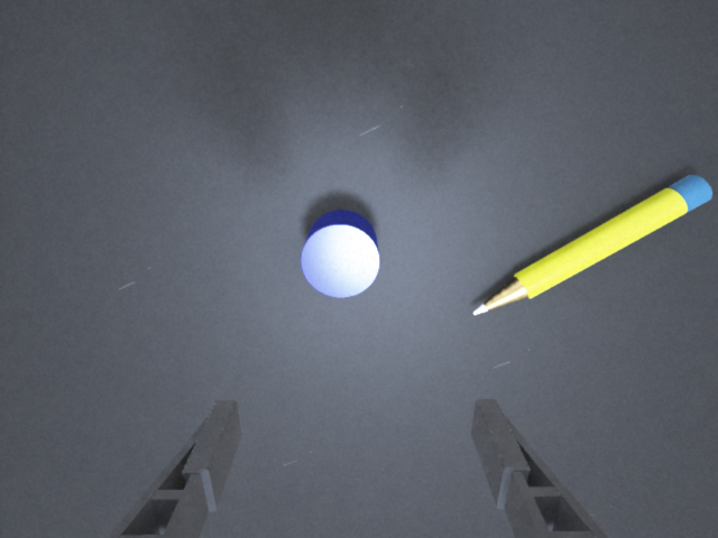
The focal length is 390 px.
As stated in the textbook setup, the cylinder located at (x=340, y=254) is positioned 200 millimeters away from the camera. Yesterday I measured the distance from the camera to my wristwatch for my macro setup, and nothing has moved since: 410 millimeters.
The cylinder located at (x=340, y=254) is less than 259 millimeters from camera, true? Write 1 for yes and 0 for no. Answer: 1
